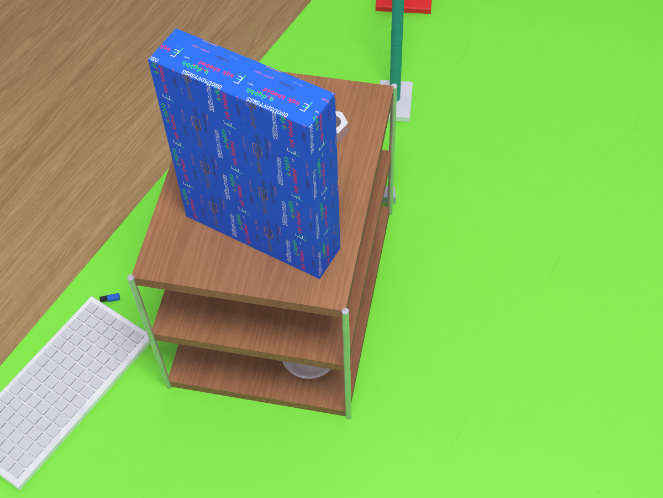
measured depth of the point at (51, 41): 297.8 cm
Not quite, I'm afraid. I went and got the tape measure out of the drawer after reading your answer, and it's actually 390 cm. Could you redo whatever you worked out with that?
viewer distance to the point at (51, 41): 390 cm
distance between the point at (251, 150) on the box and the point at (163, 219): 34.3 cm
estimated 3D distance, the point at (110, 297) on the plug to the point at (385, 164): 64.3 cm
